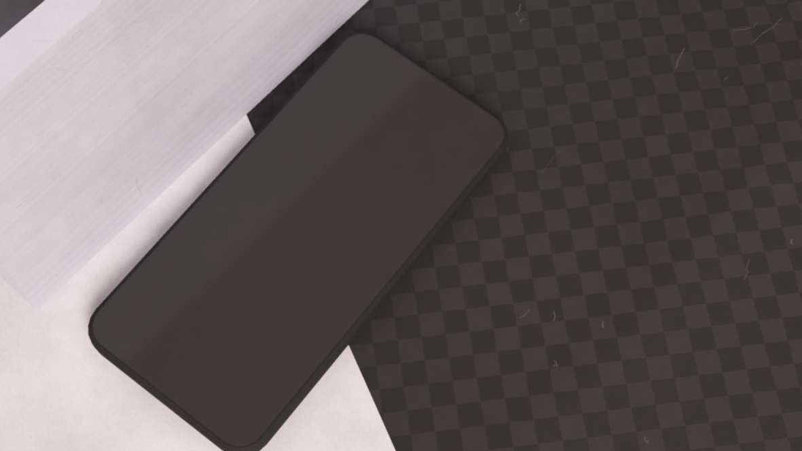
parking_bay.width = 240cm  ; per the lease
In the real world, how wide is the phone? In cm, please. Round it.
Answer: Somewhere near 8cm.
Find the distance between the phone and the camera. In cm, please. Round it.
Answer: Depth: 44cm.
